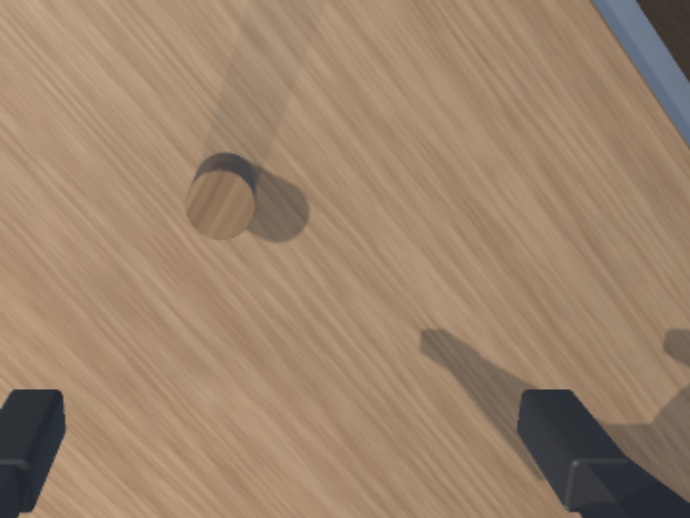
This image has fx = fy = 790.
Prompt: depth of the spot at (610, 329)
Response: 0.381 m

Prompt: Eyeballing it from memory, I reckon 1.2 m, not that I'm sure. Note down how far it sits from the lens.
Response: 0.381 m

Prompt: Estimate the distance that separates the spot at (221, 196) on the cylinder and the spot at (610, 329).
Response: 0.198 m

